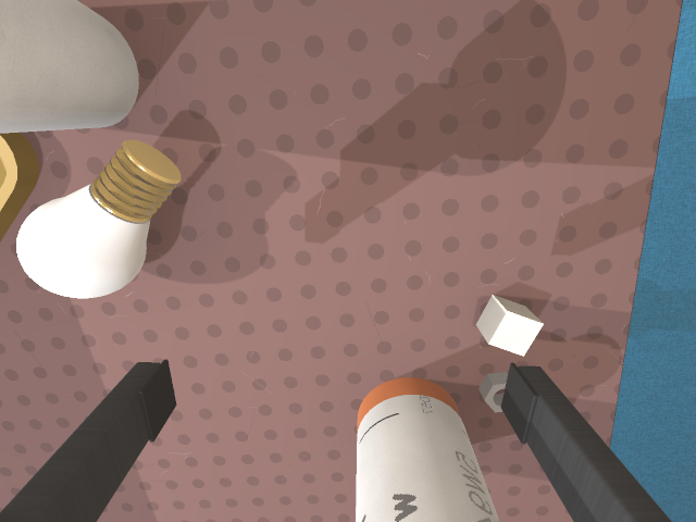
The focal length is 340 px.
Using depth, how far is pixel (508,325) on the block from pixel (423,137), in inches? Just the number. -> 4
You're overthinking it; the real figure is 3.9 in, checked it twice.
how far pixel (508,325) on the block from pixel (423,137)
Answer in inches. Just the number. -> 3.9
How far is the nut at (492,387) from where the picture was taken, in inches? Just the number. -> 7.4
